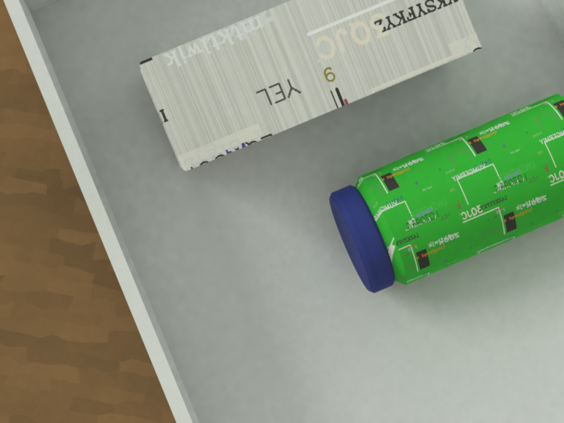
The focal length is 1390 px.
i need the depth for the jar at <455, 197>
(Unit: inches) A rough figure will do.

29

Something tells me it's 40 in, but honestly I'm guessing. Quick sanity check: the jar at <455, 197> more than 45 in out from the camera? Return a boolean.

False

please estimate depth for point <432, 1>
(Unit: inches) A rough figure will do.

29

